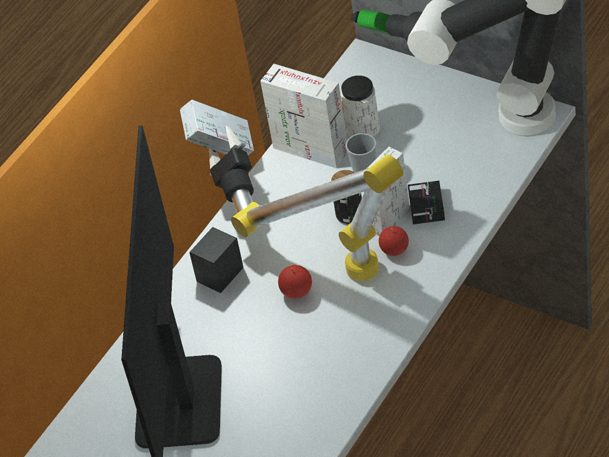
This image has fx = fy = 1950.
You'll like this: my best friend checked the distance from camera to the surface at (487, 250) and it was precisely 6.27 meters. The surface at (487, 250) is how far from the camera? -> 6.27 meters
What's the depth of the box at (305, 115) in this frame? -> Approximately 5.37 meters
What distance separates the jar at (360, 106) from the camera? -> Approximately 5.42 meters
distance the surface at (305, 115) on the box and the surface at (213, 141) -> Approximately 0.26 meters
